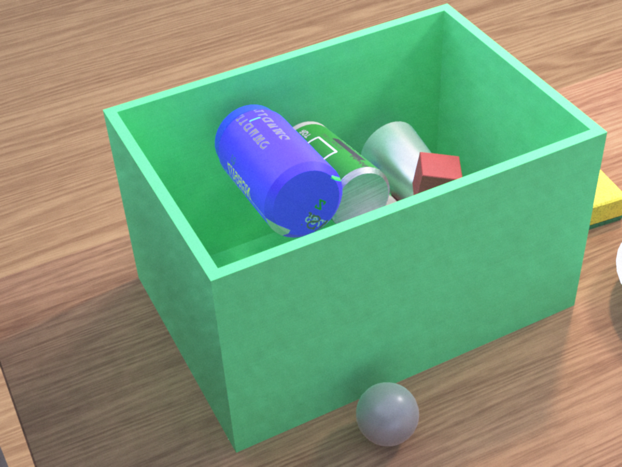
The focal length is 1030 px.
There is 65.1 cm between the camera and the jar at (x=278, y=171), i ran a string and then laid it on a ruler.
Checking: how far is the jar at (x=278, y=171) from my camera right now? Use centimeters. 65.1 cm.
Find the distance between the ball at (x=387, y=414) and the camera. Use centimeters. ~65 cm.
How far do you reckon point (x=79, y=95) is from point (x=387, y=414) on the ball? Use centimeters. ~146.3 cm.
